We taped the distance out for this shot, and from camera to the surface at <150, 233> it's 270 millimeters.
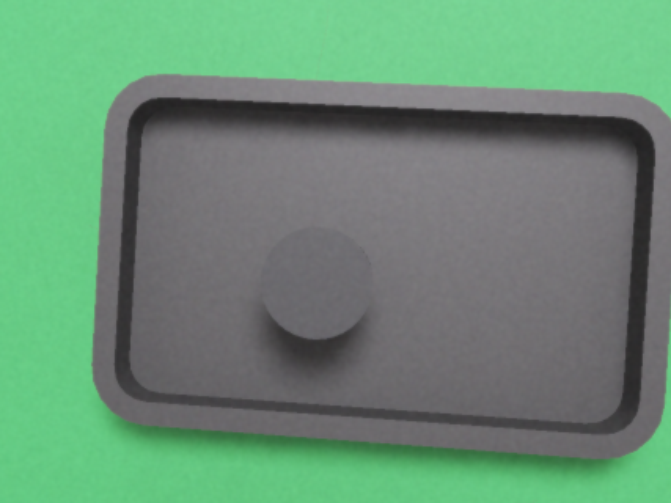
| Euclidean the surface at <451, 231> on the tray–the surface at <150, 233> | 84 millimeters. |
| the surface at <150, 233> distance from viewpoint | 270 millimeters. |
